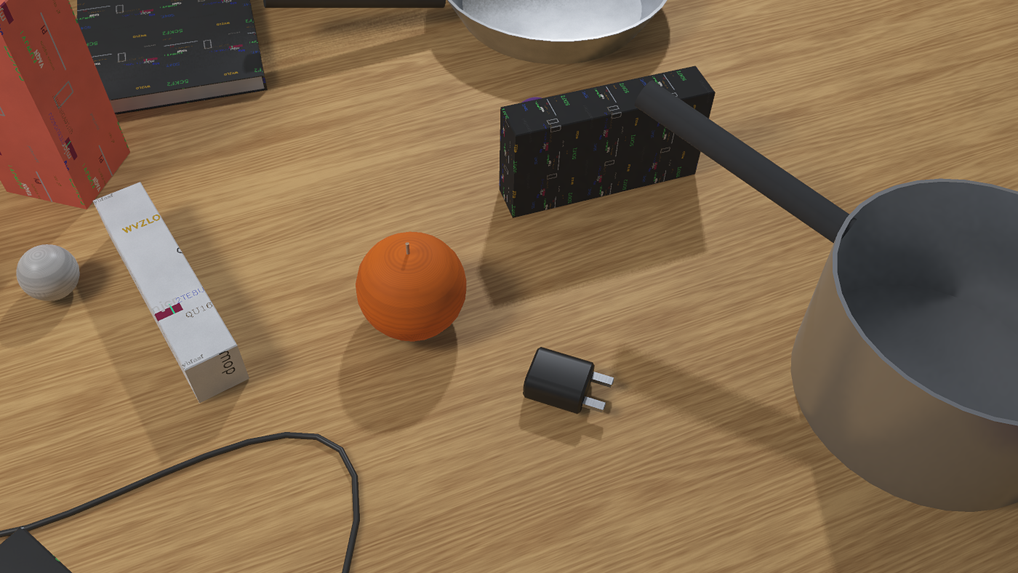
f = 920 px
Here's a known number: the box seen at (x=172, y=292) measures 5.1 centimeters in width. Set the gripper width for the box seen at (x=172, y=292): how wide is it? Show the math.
Physical size = 5.1 cm (your figure)
So the width is 5.1 cm.
